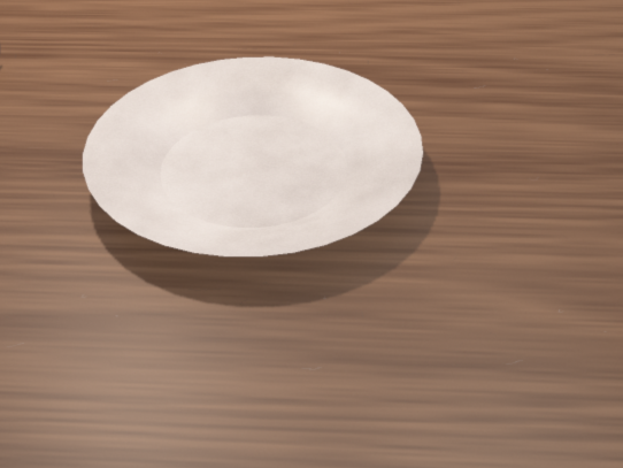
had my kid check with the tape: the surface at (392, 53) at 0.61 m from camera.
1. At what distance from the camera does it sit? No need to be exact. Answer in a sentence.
The distance from the camera to the surface at (392, 53) is 0.61 m.
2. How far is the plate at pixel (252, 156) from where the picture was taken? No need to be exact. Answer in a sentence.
The range from the camera to the plate at pixel (252, 156) is 0.53 m.
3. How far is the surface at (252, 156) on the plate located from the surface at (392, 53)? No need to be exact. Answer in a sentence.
In the real scene, the surface at (252, 156) on the plate and the surface at (392, 53) are separated by 0.13 m, point to point.
